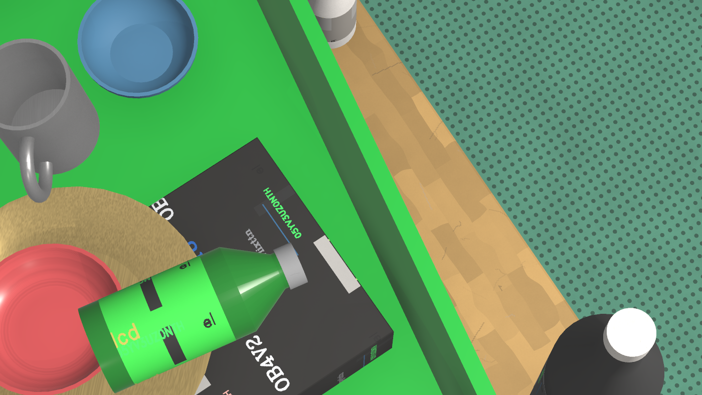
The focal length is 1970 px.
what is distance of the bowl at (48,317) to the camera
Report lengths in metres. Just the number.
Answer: 1.4
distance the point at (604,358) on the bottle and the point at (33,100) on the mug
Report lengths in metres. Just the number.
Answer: 0.49
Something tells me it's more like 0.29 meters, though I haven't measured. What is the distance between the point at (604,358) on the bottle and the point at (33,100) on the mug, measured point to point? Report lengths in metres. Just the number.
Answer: 0.49
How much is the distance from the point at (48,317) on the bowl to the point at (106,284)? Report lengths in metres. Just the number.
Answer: 0.05
